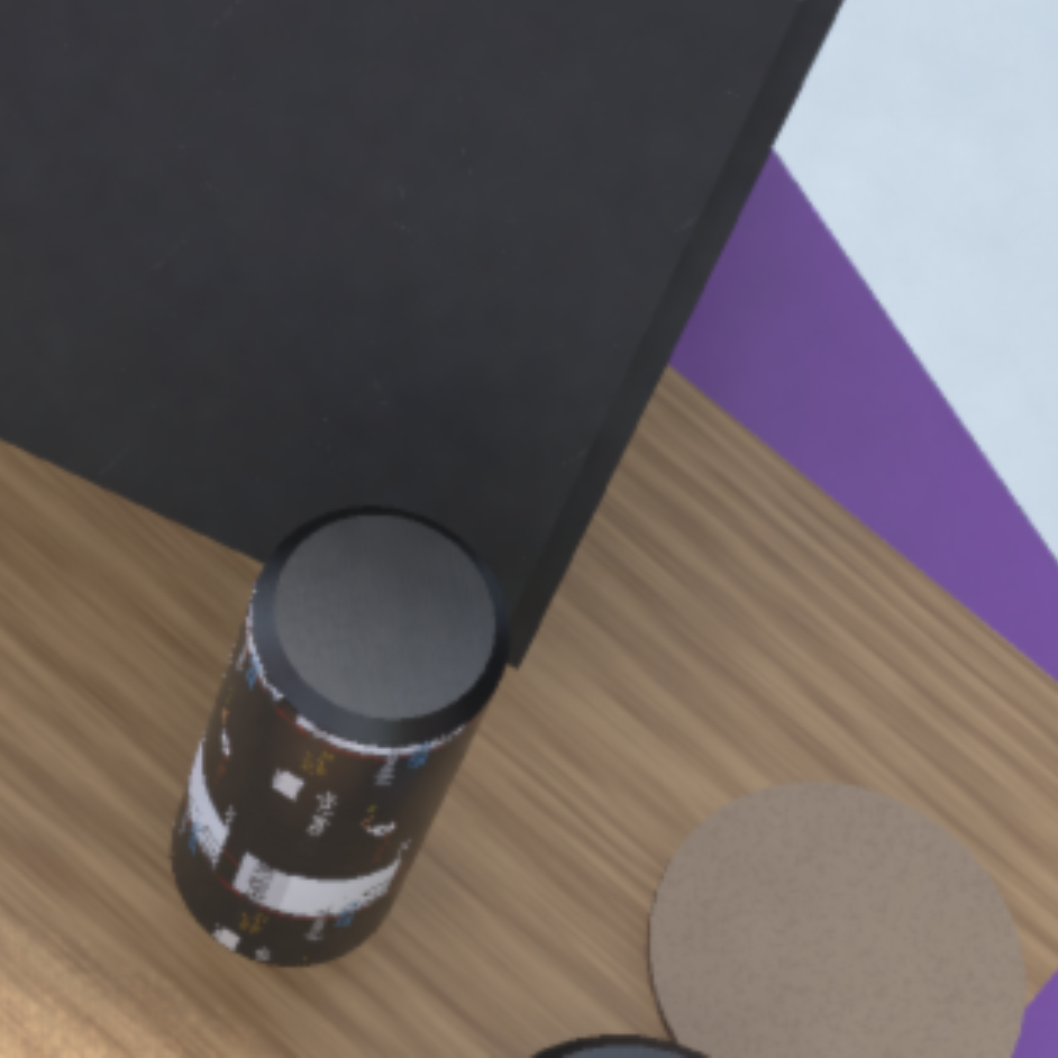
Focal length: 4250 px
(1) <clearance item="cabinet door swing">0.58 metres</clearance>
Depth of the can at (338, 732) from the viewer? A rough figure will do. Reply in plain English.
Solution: The depth is 0.84 metres.
